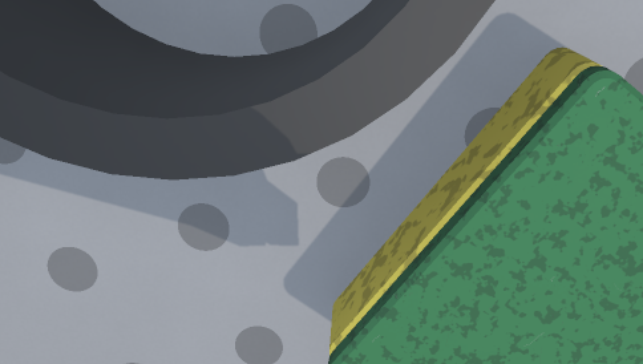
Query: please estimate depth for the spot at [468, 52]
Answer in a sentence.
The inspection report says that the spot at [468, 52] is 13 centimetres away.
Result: The camera is 13 centimetres from the spot at [468, 52].
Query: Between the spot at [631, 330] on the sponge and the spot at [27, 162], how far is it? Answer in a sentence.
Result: It comes to 12.5 centimetres.
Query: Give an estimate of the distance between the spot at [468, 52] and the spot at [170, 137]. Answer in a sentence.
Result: I get 6.7 centimetres.
